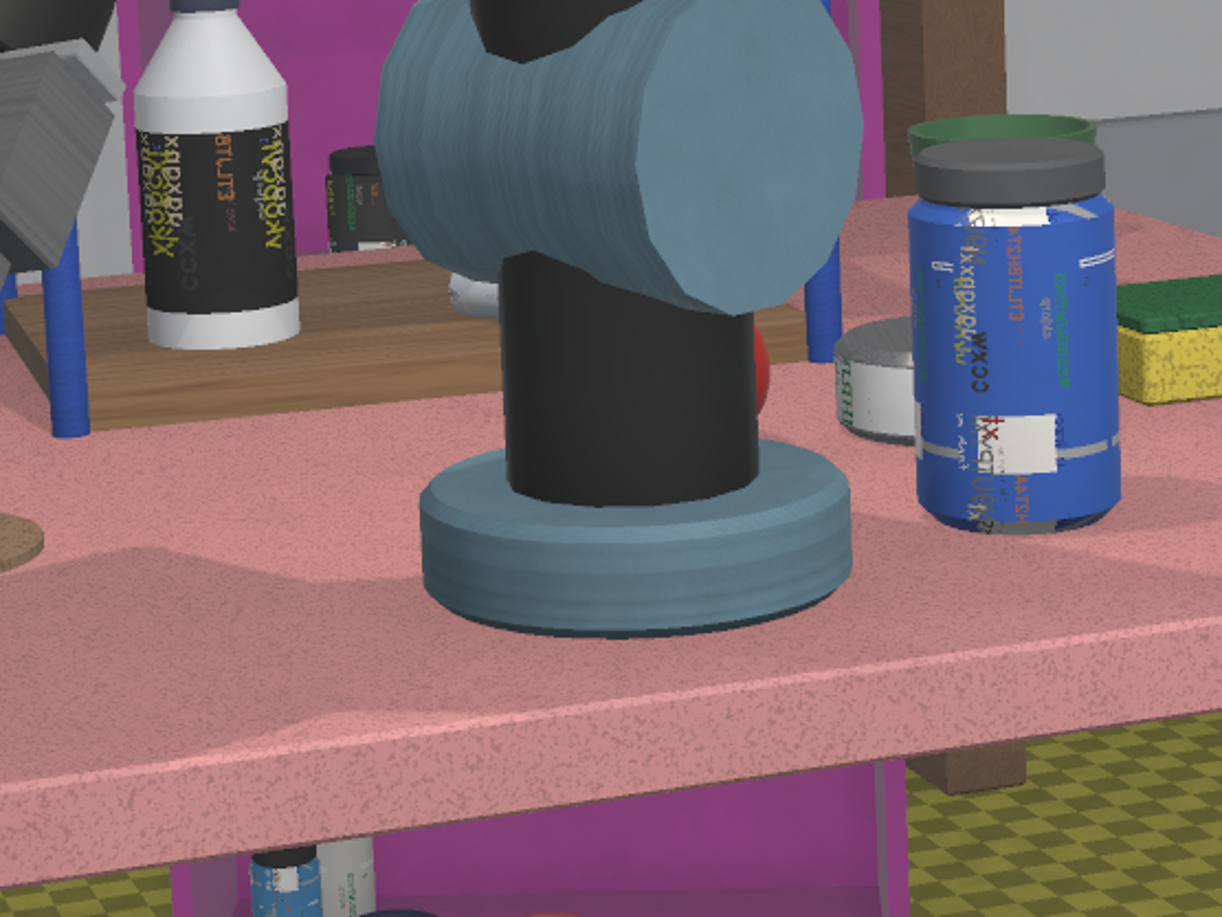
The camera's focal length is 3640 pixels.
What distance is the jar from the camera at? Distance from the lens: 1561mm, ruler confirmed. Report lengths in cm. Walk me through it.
Depth = 156.1 cm (your figure)
There's nothing to calculate: the depth is 156.1 cm.
